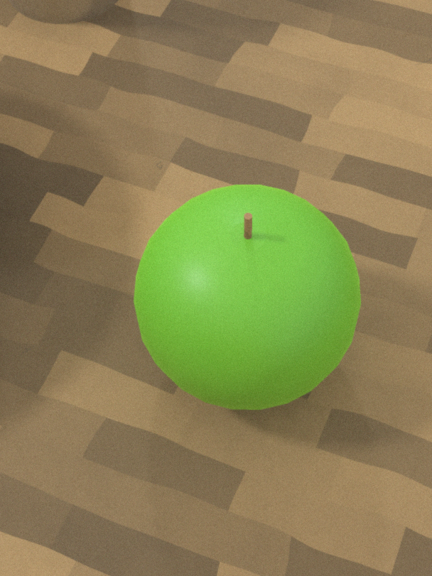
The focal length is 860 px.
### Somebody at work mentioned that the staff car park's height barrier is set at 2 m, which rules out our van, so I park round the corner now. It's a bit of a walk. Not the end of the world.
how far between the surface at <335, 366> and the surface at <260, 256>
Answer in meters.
0.049 m

